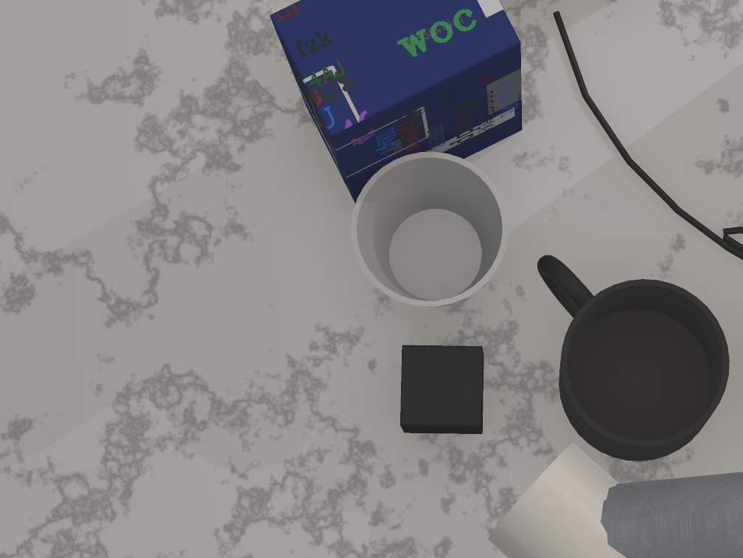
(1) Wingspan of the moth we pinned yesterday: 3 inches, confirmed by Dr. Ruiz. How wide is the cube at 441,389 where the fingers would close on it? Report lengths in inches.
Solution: Roughly 1.7 inches.
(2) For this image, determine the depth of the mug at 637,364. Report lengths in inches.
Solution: Roughly 48.3 inches.
